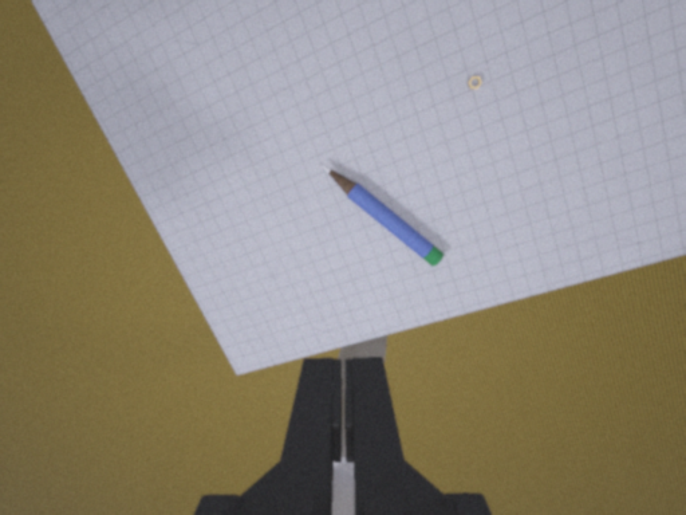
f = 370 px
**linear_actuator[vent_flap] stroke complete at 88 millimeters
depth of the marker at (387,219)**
355 millimeters.

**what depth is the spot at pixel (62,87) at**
1325 millimeters.

